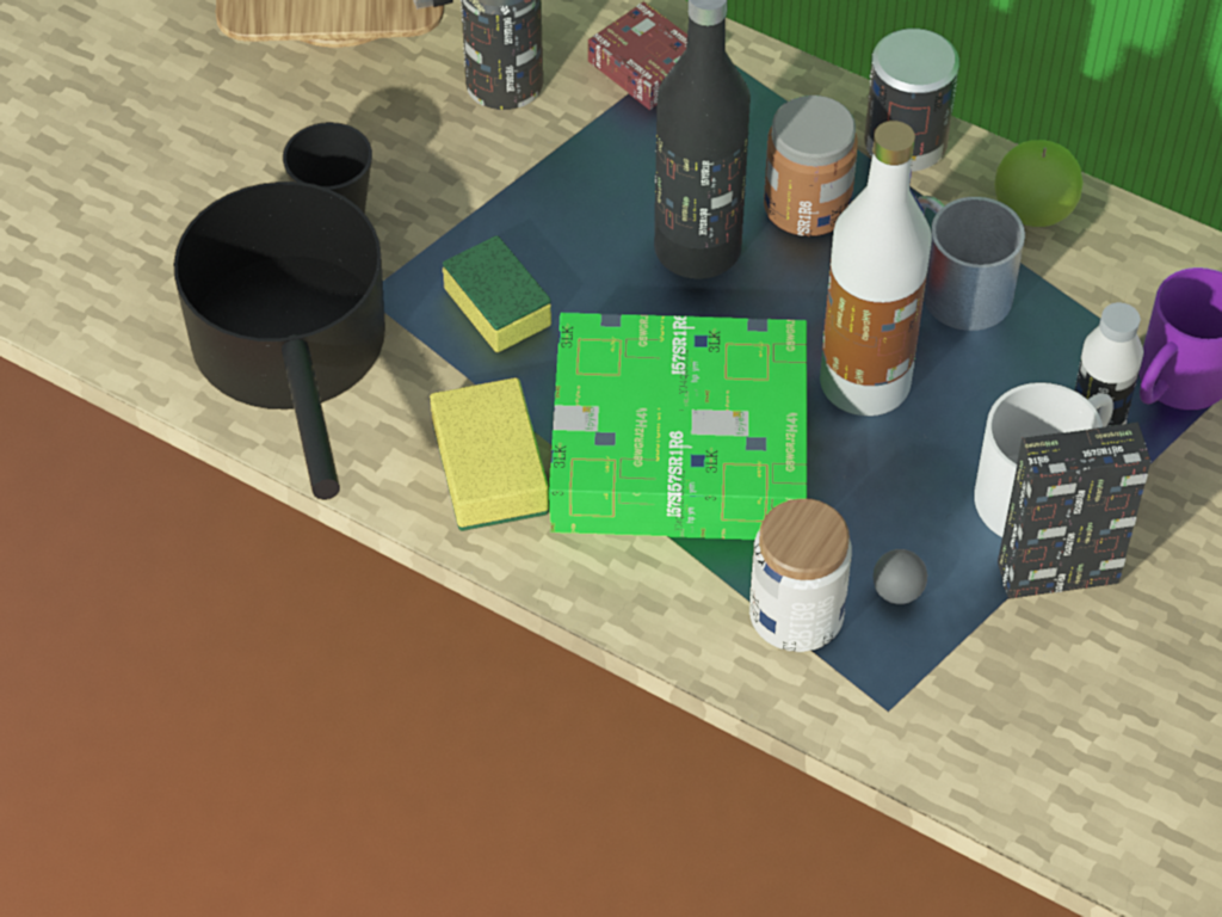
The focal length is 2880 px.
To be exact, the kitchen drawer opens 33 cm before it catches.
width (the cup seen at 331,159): 8 cm
